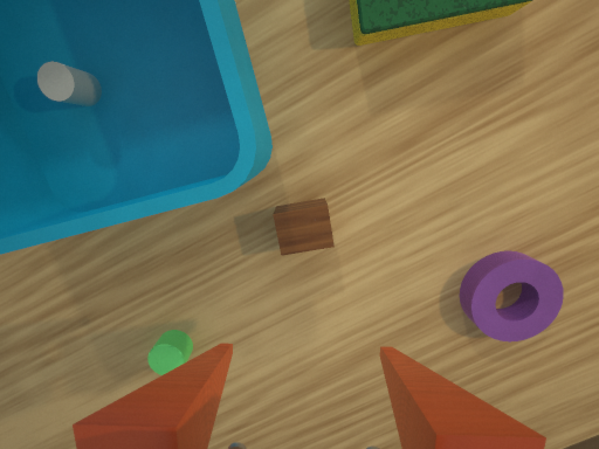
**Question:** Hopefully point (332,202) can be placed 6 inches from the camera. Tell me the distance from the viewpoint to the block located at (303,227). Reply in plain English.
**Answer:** It's roughly 8.4 inches from the lens.

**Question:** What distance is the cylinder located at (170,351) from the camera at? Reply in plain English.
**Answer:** 9.7 inches or so.

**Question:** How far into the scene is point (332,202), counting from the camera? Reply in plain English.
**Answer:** Somewhere near 9.4 inches.

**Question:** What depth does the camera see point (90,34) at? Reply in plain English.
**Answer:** Looks like 8.3 inches.

